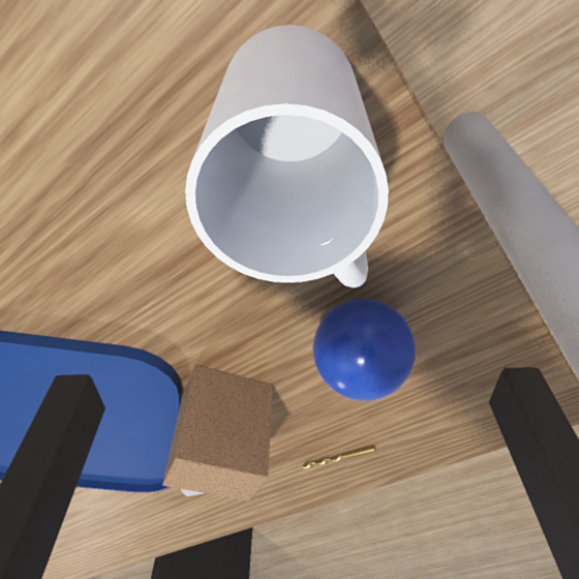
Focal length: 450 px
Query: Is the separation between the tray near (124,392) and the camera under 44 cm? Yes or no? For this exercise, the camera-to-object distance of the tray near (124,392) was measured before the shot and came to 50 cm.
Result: No
